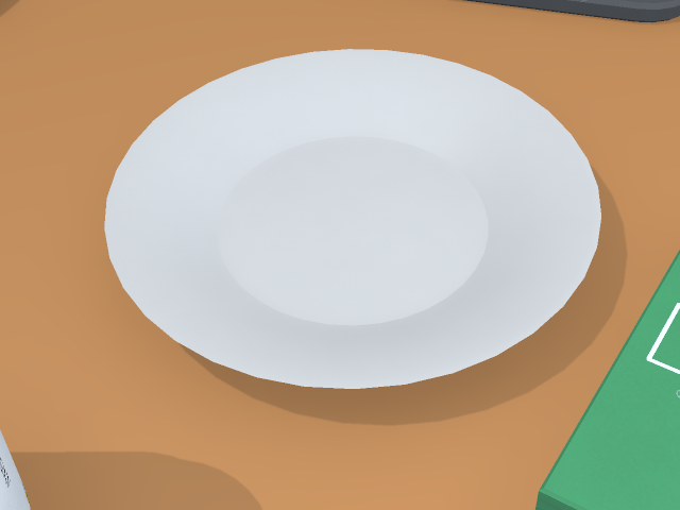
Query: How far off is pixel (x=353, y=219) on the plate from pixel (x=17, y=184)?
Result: Roughly 0.132 meters.
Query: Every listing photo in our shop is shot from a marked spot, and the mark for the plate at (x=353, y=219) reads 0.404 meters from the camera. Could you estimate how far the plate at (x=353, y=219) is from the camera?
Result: It's 0.404 meters, as stated.
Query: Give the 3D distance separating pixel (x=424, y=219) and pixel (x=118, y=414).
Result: It comes to 0.129 meters.
